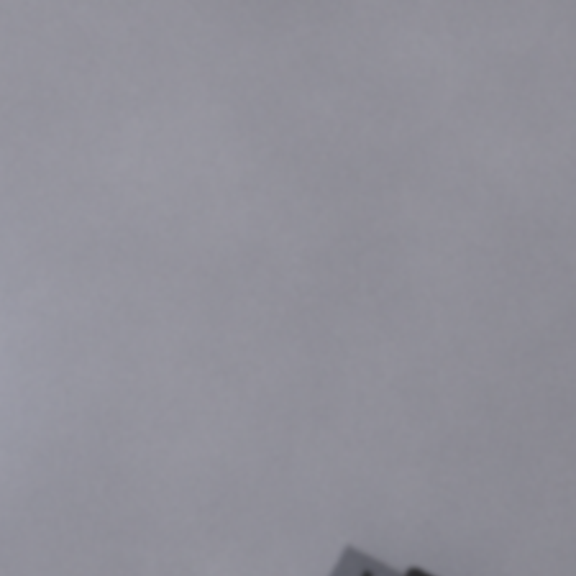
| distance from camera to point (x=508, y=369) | 183 mm |
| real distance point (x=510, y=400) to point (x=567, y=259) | 30 mm |
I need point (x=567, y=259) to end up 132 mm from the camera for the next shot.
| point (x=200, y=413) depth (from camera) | 181 mm |
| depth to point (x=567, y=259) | 189 mm |
